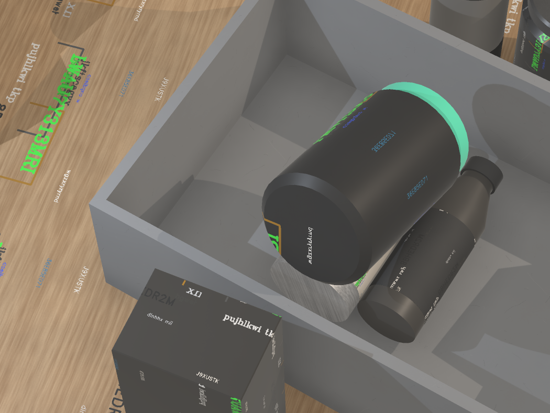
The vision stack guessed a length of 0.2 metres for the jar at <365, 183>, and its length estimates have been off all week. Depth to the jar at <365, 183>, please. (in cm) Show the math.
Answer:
Physical size ≈ 16.4 cm
Edges: (285, 260), (445, 100)
Size in the image = √((445 − 285)² + (260 − 100)²) = 226 px
Focal length ≈ 1800 px
Depth = focal length × physical size ÷ size in the image = 1800 × 16.4 ÷ 226 = 130.6 cm
